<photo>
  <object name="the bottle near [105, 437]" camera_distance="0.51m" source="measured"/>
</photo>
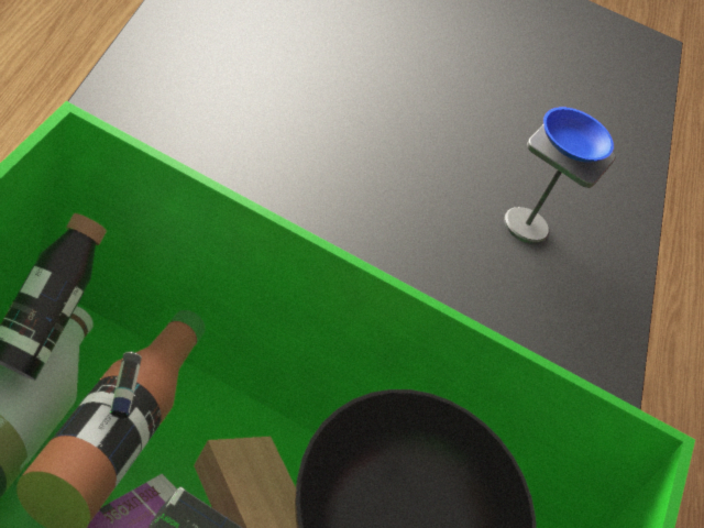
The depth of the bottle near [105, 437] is 0.51m.
